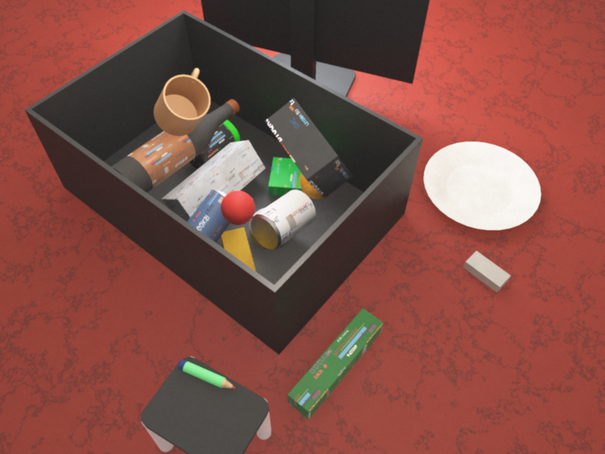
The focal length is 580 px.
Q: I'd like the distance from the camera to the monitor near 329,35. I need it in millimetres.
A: 1289 mm
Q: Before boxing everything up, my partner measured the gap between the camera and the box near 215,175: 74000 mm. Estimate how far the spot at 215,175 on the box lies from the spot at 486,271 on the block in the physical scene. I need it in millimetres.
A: 550 mm
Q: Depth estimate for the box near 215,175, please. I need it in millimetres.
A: I think there's been a mix-up: it looks like 1134 mm, not 74000 mm.
